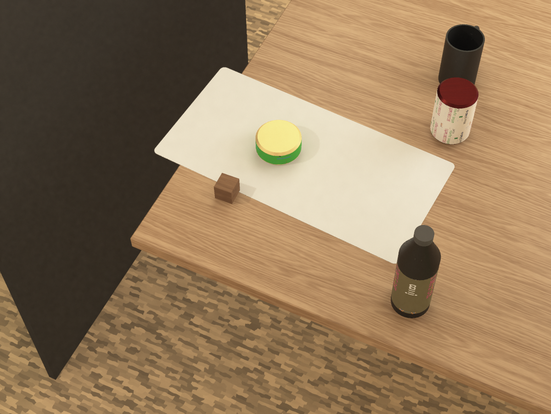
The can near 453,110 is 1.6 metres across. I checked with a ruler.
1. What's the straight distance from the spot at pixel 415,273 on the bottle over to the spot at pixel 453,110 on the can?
It's about 0.38 metres.
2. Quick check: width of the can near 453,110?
I think there's been a mix-up: it looks like 0.07 metres, not 1.6 metres.
